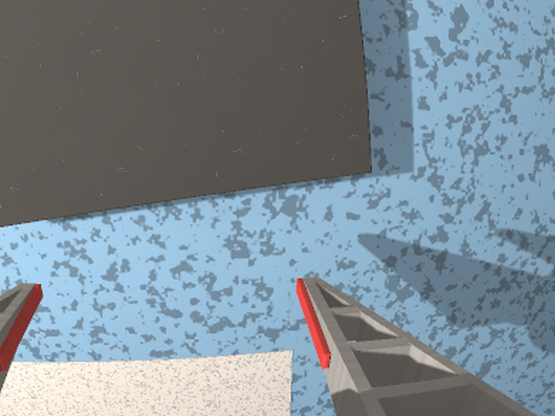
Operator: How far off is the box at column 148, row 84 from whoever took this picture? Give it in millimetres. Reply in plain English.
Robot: Depth: 187 mm.
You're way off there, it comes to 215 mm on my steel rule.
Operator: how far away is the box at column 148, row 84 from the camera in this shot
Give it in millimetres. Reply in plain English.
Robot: The depth is 215 mm.
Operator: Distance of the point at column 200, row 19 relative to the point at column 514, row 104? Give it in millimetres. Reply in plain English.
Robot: It comes to 223 mm.
